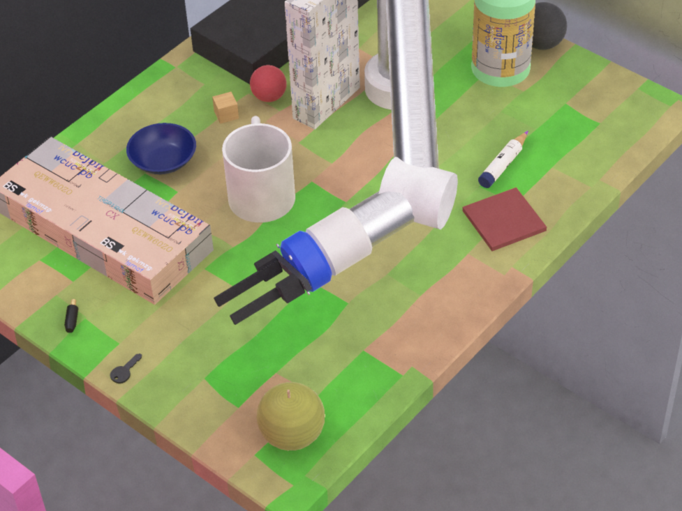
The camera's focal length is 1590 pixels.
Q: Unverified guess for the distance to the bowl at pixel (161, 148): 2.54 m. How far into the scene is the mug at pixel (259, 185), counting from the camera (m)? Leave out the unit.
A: 1.7
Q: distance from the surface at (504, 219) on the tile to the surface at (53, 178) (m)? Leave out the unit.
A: 0.49
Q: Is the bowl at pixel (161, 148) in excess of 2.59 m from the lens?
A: No.
